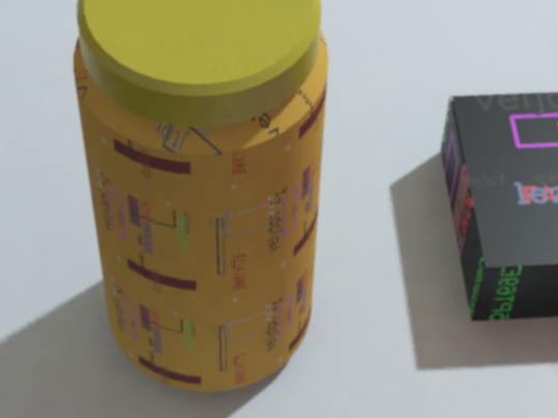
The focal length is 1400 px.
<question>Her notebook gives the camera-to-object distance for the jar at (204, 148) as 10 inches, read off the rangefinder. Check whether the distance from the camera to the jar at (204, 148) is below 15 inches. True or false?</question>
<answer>True.</answer>
